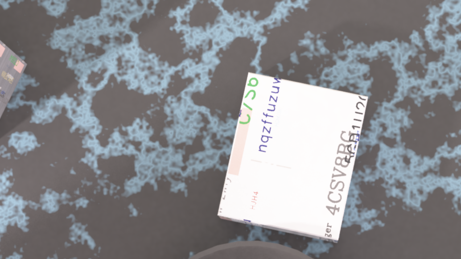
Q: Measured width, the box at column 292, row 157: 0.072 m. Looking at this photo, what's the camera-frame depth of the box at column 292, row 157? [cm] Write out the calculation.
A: Actual size = 7.2 cm (as stated)
Edges: (233, 144), (352, 169)
Size in the image = √((352 − 233)² + (169 − 144)²) = 122 px
Focal length ≈ 1350 px
Depth = focal length × actual size ÷ size in the image = 1350 × 7.2 ÷ 122 = 79.7 cm
